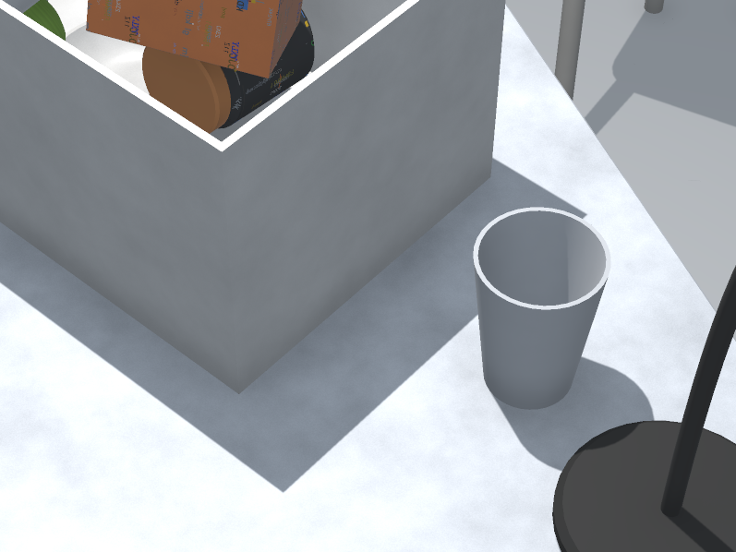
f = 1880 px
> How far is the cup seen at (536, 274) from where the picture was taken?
About 119.9 cm.
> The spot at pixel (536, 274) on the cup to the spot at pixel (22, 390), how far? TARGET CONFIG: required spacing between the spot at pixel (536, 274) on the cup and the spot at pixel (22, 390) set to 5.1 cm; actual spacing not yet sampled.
About 33.9 cm.
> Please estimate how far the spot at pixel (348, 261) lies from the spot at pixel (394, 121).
About 10.5 cm.
